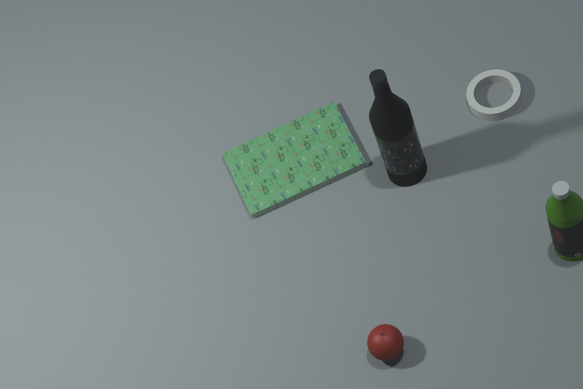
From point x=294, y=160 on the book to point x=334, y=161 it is 0.08 meters.
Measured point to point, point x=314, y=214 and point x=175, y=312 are 0.32 meters apart.
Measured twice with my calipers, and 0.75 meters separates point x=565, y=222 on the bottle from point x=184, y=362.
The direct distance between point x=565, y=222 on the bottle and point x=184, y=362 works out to 0.75 meters.
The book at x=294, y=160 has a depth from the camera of 3.83 meters.
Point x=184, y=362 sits 3.65 meters from the camera.
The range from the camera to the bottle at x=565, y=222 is 3.48 meters.
